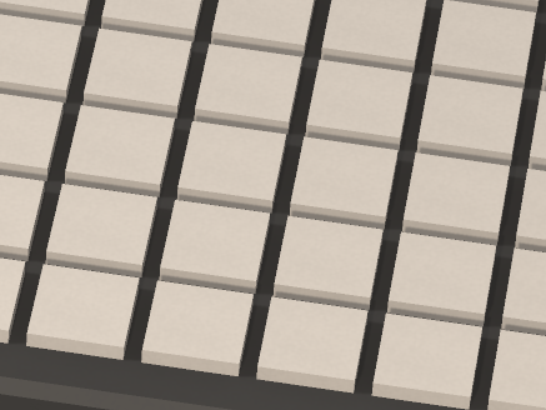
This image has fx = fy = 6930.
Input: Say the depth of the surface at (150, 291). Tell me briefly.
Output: Close to 114 centimetres.
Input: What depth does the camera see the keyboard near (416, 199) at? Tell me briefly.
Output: About 116 centimetres.
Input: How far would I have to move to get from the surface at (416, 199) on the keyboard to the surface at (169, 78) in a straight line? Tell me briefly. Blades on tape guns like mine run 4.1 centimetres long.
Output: Somewhere around 5 centimetres.
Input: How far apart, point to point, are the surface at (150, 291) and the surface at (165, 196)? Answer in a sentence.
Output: It comes to 2 centimetres.
